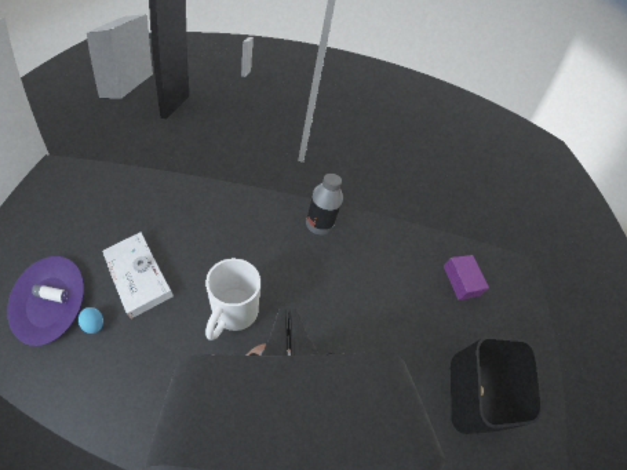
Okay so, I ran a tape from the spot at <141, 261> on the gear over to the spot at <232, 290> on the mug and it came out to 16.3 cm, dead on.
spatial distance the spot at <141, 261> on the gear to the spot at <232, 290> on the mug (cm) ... 16.3
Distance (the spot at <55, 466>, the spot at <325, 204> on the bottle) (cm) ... 139.1
